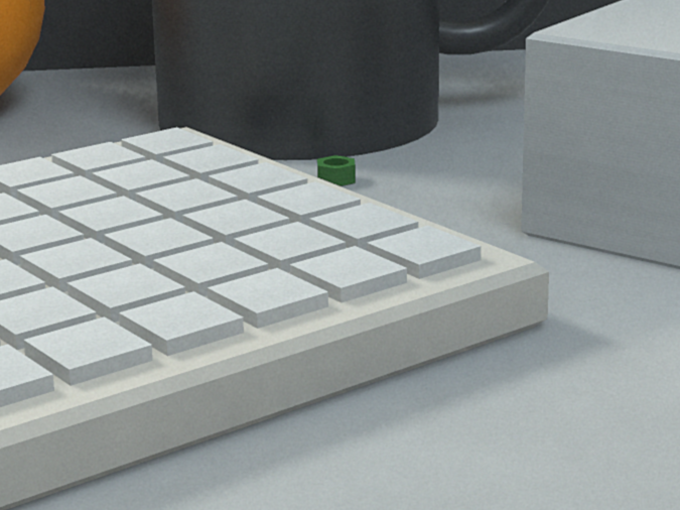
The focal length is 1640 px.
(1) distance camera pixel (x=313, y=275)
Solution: around 31cm
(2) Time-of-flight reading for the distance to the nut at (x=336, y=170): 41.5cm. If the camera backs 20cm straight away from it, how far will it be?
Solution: 61.5cm
